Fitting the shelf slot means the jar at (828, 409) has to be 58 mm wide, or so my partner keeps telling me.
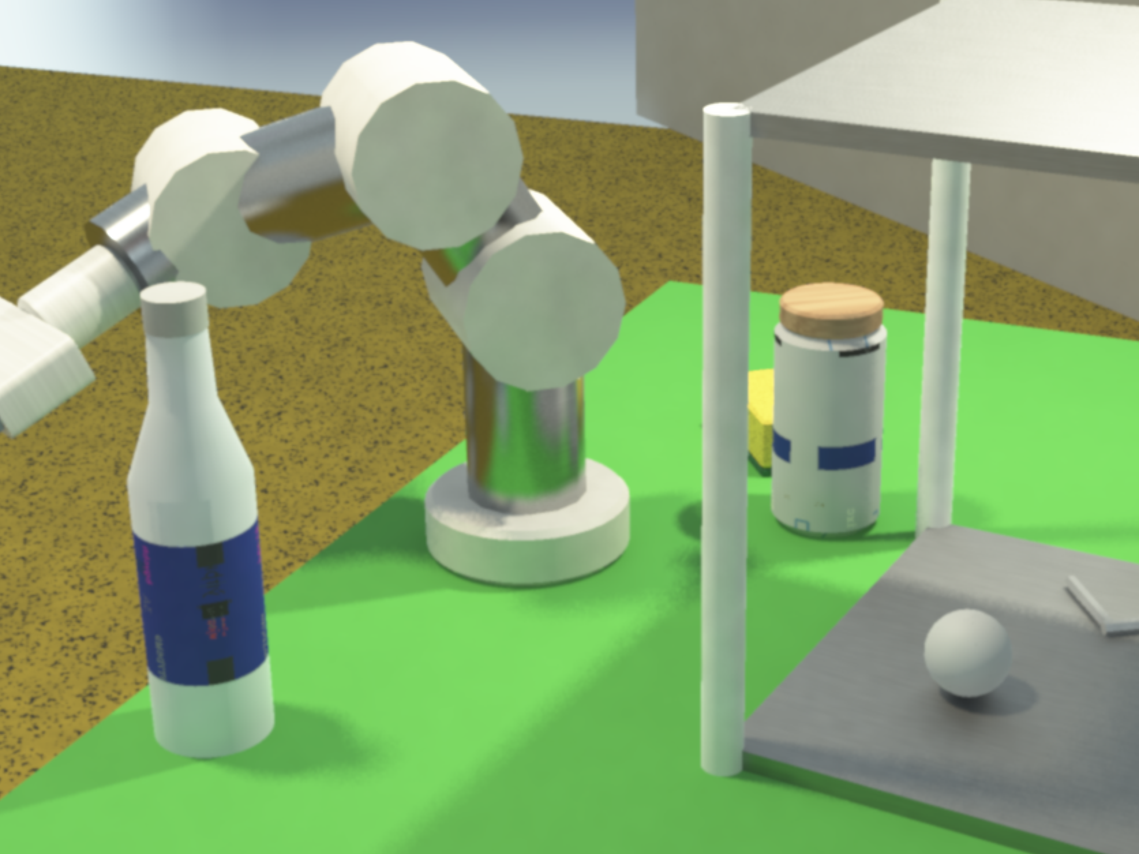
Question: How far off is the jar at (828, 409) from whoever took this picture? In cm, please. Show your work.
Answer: Physical span ≈ 6.3 cm
Endpoints: (774, 409), (883, 411)
Apparent span = sqrt((883 - 774)^2 + (411 - 409)^2) = 109 px
Focal length ≈ 2020 px
Distance from the camera = focal length * physical span / apparent span = 2020 * 6.3 / 109 = 116.8 cm
